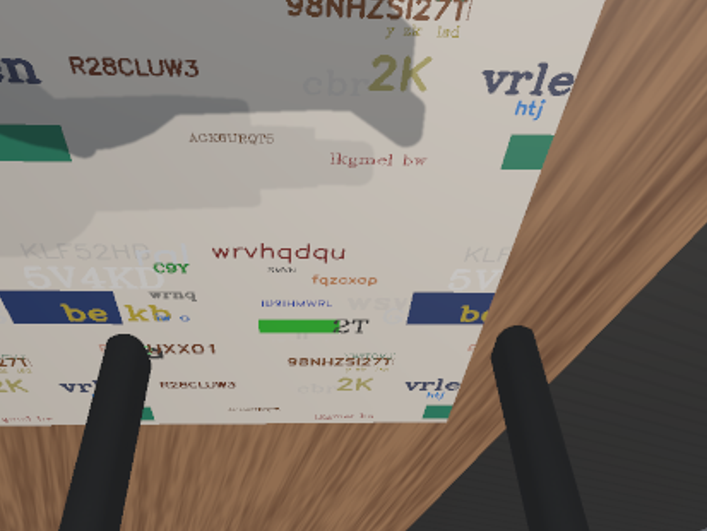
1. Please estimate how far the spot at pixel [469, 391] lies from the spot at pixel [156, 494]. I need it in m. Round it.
0.18
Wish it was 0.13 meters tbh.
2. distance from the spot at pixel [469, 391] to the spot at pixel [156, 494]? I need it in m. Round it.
0.18
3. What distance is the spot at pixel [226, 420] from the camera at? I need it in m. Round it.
0.27
